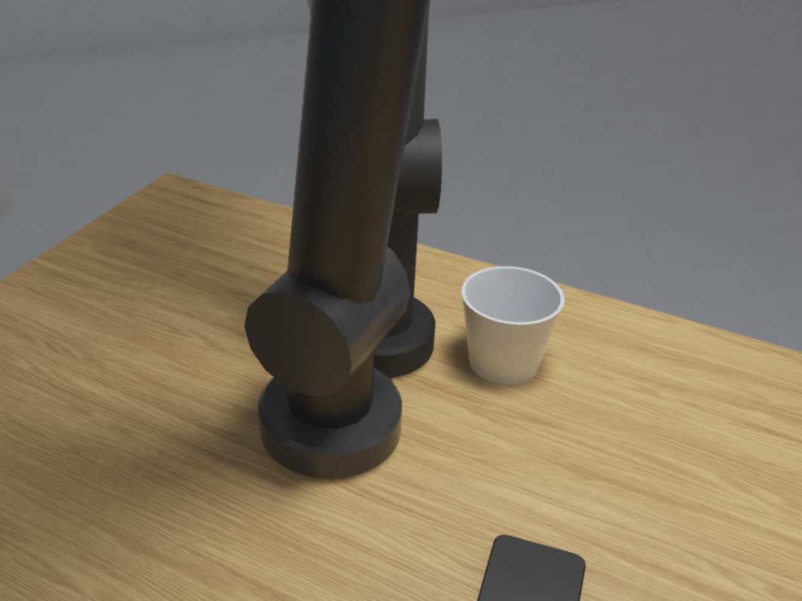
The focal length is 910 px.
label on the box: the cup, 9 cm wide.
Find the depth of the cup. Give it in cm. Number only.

93

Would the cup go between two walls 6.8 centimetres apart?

No

